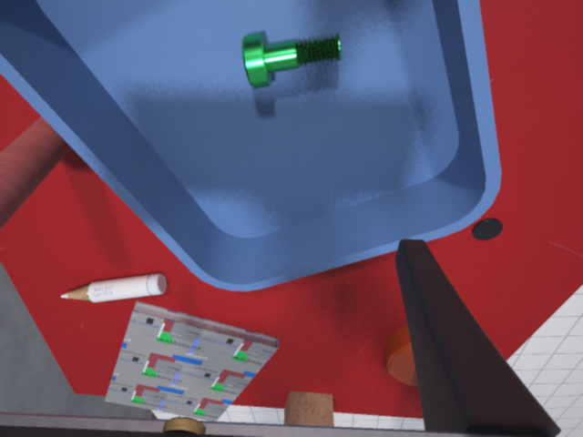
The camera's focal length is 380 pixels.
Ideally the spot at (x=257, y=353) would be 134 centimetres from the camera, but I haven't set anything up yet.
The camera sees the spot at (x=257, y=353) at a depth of 35 centimetres.
